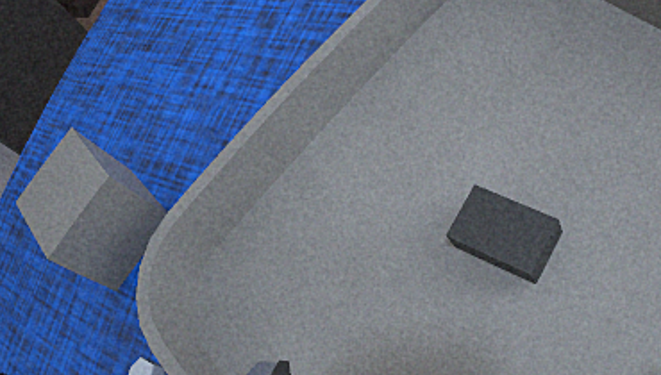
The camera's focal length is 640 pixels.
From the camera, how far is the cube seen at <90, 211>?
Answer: 29.3 centimeters
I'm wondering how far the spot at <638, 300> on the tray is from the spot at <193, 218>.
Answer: 19.1 centimeters
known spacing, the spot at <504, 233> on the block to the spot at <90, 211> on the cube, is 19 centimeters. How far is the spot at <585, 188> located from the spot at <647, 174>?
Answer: 2.6 centimeters
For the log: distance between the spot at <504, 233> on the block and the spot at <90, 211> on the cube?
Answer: 19 centimeters
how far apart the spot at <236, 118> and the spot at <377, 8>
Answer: 10.2 centimeters
